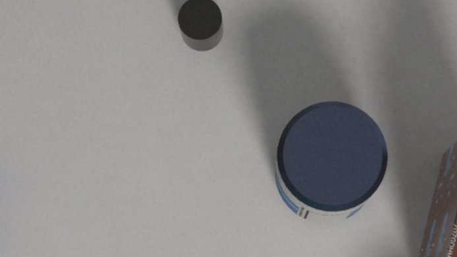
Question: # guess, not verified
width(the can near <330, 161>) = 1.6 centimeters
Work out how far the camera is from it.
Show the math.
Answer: Real size ≈ 7.2 cm
Edge pixels: (287, 125), (369, 197)
Size in pixels = sqrt((369 - 287)^2 + (197 - 125)^2) = 109 px
Focal length ≈ 1340 px
Depth = focal length * real size / size in pixels = 1340 * 7.2 / 109 = 88.5 cm
